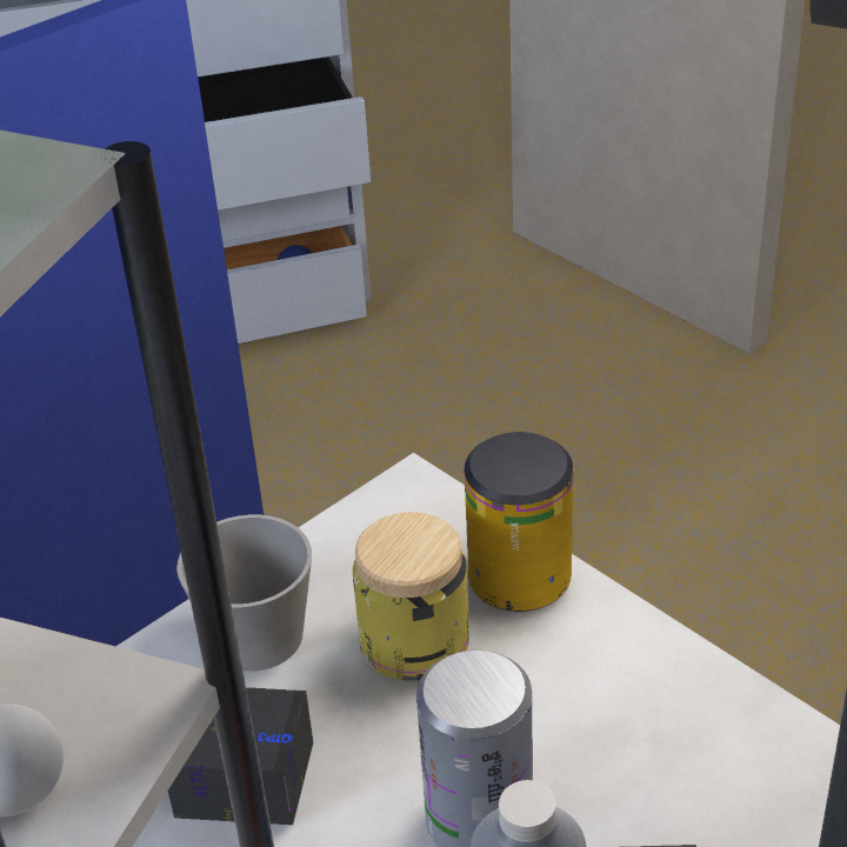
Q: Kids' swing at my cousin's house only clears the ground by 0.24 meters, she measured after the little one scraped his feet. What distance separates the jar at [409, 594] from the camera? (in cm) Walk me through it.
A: Physical span ~ 7.2 cm
Opposite edges: (355, 599), (467, 593)
Span in pixels = sqrt((467 - 355)**2 + (599 - 593)**2) = 112 px
Focal length ~ 1590 px
Depth = focal length * physical span / span in pixels = 1590 * 7.2 / 112 = 102.2 cm
